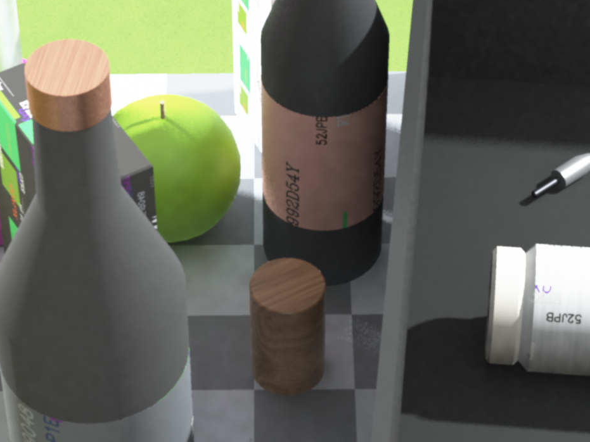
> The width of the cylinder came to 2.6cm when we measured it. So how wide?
2.6cm
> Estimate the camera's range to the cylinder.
78.5cm
